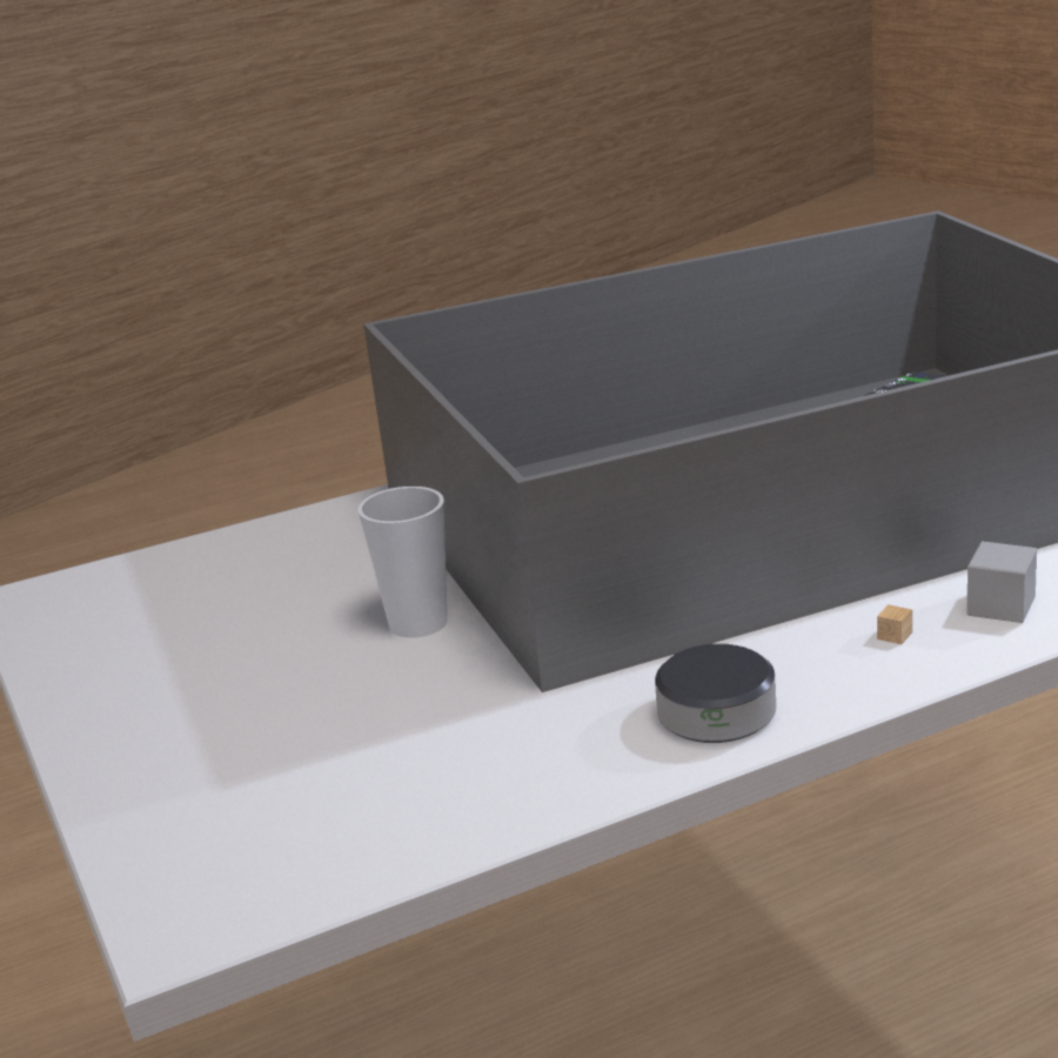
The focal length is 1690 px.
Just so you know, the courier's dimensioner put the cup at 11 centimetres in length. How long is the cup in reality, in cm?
11 centimetres
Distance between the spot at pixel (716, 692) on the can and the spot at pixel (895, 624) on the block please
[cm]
16.7 centimetres
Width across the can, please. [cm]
7.7 centimetres
